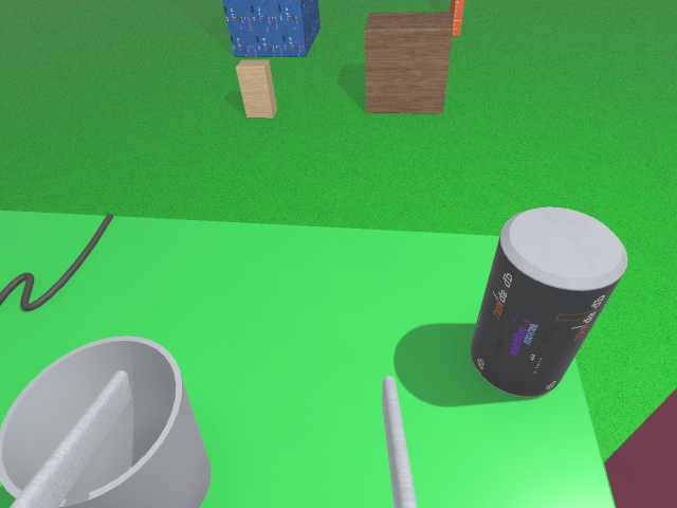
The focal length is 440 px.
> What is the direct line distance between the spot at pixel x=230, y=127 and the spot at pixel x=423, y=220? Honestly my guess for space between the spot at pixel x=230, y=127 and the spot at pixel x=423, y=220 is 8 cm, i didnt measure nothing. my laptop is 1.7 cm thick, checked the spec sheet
114.5 cm.
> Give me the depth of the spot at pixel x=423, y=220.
159.5 cm.
